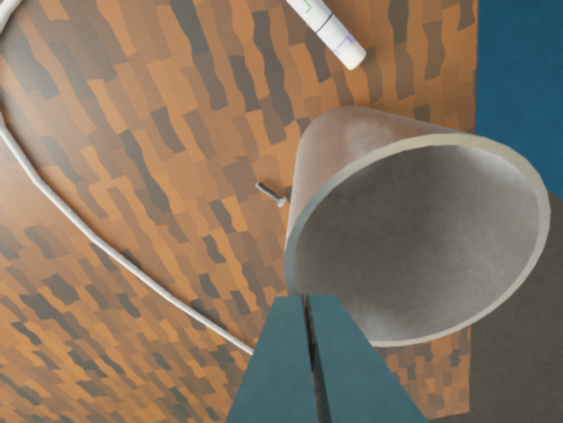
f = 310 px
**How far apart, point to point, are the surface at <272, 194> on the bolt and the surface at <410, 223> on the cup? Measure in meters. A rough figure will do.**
0.08 metres.

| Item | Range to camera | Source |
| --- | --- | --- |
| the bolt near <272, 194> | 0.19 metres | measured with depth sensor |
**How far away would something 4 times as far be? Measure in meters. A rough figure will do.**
0.76 metres.

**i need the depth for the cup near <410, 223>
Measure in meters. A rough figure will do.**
0.16 metres.

